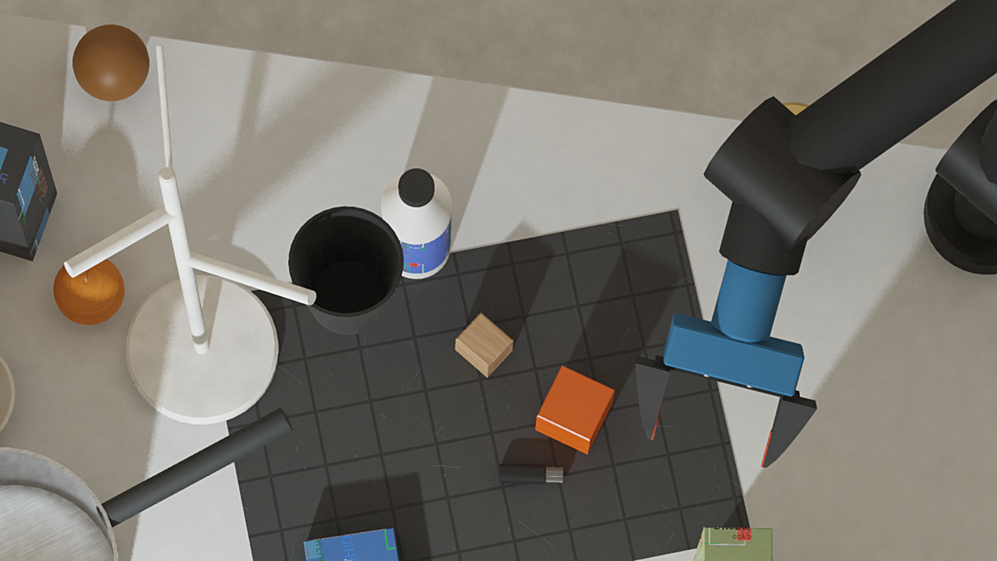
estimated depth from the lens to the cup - 3.16 m.
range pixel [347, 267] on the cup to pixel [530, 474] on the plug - 0.29 m.
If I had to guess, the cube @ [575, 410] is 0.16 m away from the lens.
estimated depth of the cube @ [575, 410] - 3.31 m.
